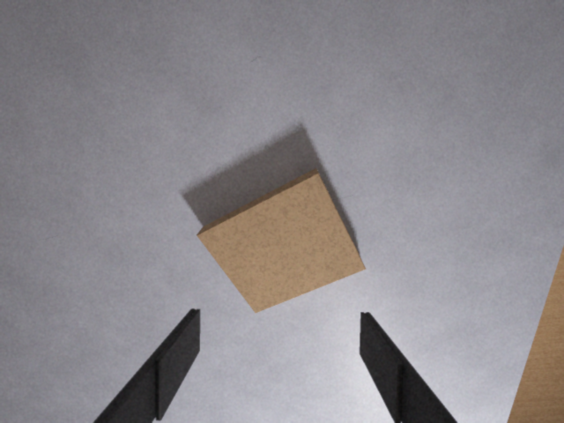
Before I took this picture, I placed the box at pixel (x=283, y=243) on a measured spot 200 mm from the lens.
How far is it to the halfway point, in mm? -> 100 mm
